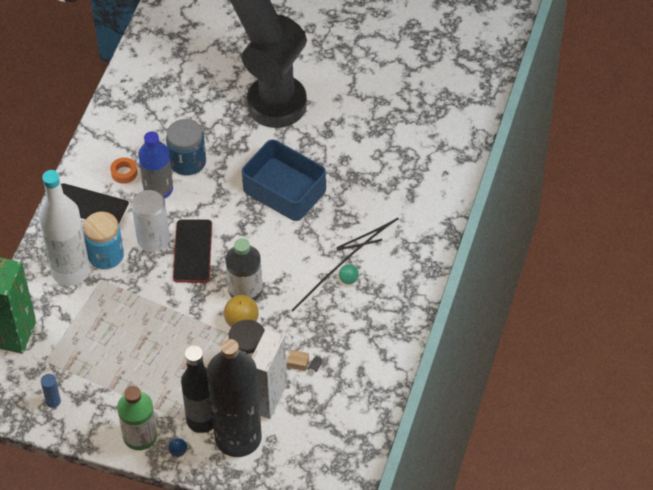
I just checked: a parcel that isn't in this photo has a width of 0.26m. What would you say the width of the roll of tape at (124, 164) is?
0.05m

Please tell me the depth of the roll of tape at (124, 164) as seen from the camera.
3.91m

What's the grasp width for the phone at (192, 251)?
0.07m

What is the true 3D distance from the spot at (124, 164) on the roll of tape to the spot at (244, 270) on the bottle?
0.43m

